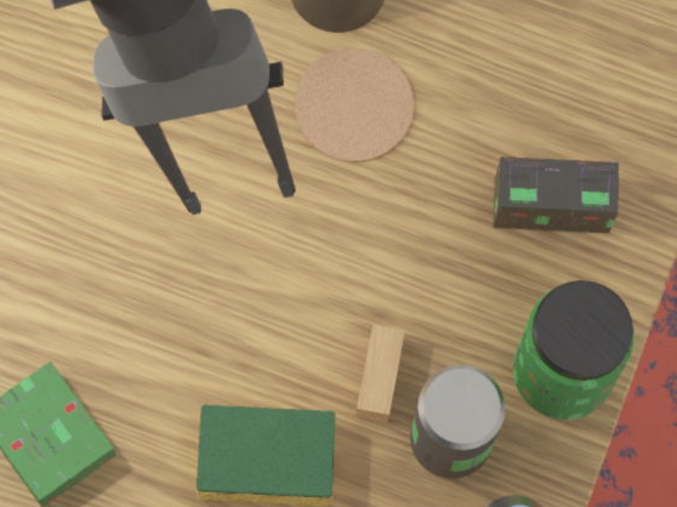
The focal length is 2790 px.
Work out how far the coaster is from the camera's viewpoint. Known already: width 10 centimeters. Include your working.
Real size = 10.0 cm, as given
Edges: (295, 105), (413, 105)
Size in the image = 413 − 295 = 118 px
Distance = focal length × real size ÷ size in the image = 2790 × 10.0 ÷ 118 = 236.4 cm
